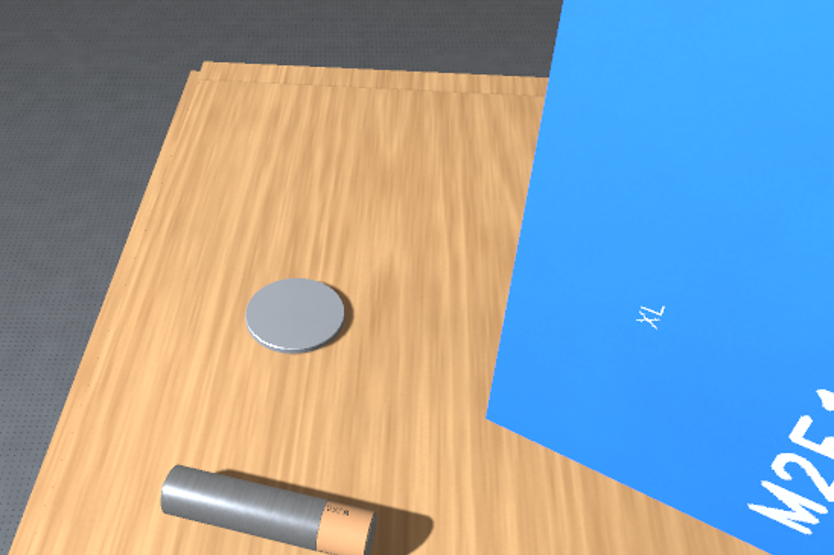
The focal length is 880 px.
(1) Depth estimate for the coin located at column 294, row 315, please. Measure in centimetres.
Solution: 22.7cm
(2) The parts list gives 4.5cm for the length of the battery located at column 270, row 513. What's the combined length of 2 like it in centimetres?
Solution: 9cm
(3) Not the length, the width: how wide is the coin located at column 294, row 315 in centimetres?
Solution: 2.6cm
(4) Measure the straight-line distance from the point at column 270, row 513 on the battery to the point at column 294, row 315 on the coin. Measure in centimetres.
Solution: 6.4cm
